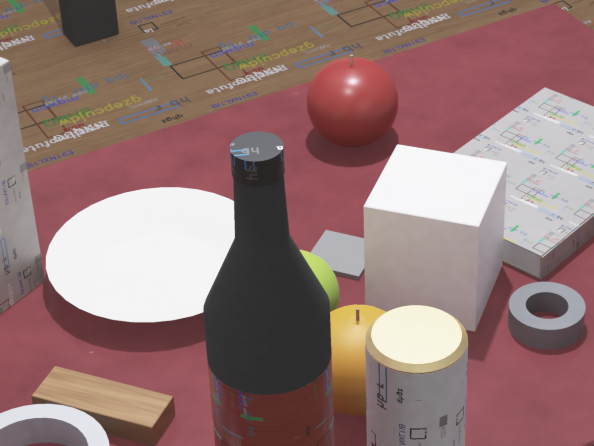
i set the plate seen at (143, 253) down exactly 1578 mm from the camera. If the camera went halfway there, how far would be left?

Going by the figure you gave, it's 789 mm.

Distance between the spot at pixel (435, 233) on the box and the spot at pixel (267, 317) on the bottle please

It comes to 337 mm.

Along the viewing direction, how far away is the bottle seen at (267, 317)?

The depth is 1123 mm.

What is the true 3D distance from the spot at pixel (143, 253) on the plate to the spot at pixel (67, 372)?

197 mm

